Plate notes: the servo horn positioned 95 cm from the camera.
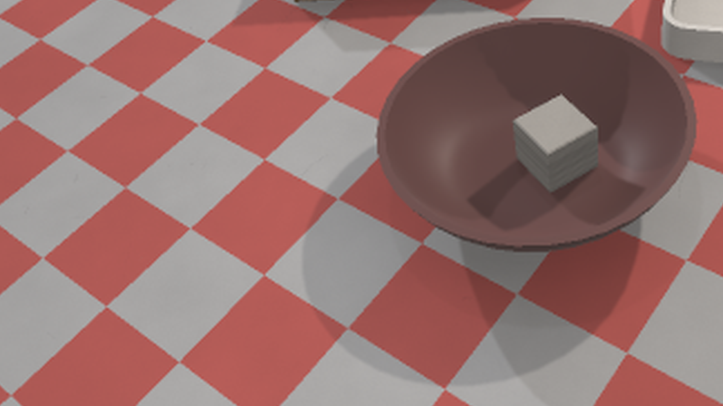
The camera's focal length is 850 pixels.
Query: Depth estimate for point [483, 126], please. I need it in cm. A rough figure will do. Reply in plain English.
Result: Point [483, 126] sits about 32 cm away.
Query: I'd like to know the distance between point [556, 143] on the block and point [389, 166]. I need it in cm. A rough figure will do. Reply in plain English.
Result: About 6 cm.
